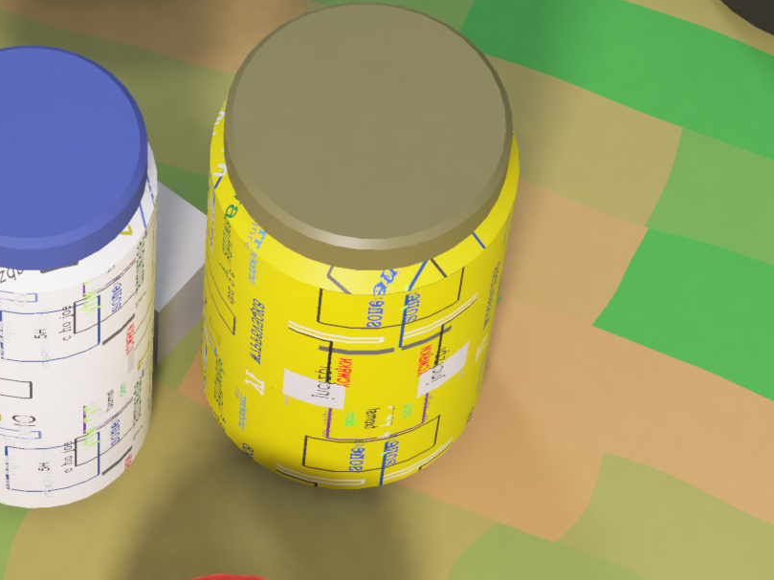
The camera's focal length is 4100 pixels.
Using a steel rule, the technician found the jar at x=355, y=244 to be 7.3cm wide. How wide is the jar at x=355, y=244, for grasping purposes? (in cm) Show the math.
Actual size ≈ 7.3 cm (as stated)
Answer: 7.3 cm
